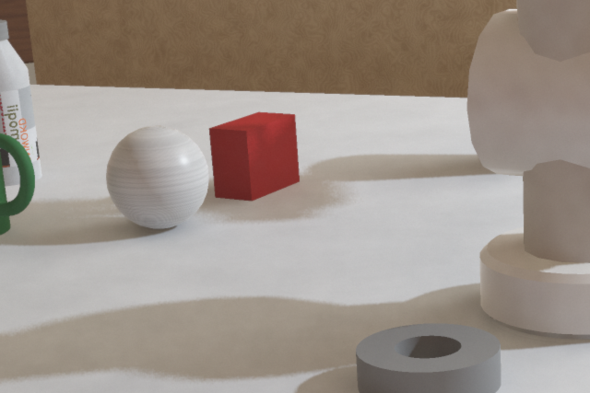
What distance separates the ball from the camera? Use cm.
96.8
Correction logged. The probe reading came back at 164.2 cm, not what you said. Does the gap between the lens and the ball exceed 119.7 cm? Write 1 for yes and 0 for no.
1
